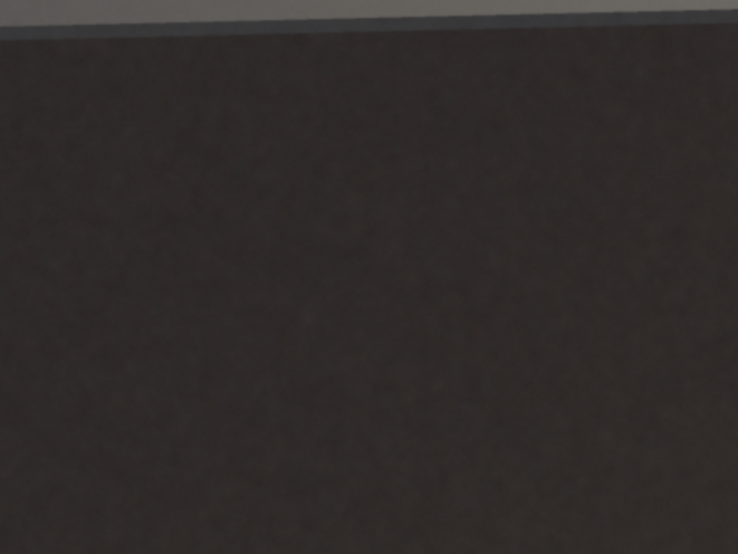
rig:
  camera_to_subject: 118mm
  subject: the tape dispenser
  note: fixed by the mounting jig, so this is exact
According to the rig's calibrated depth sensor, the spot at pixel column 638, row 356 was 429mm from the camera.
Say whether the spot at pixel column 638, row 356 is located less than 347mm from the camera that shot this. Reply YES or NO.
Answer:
NO
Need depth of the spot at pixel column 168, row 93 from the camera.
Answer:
The range from the camera to the spot at pixel column 168, row 93 is 379mm.
